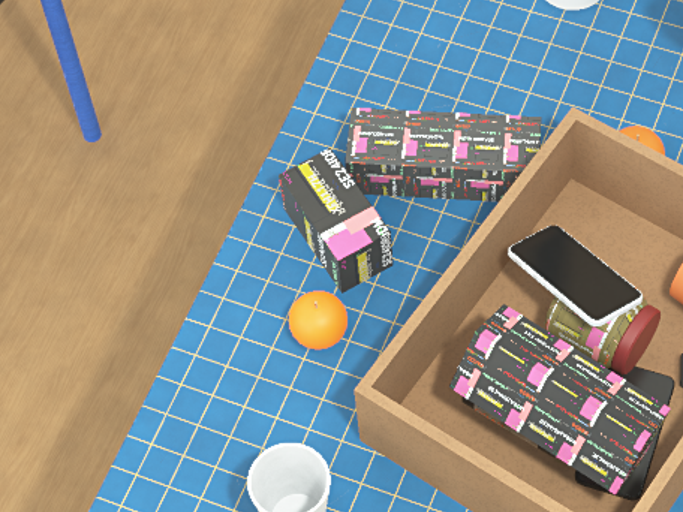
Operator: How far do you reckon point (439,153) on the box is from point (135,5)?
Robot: Close to 1.1m.
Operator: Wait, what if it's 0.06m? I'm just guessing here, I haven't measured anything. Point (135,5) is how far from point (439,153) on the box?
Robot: Close to 1.1m.
